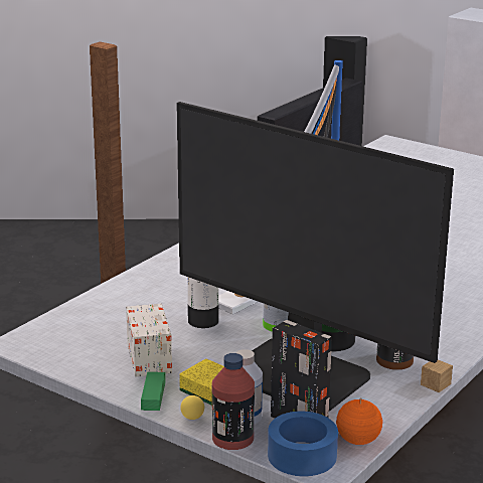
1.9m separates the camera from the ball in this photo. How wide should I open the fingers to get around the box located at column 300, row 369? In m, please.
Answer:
about 0.1m
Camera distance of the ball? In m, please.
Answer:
1.9m
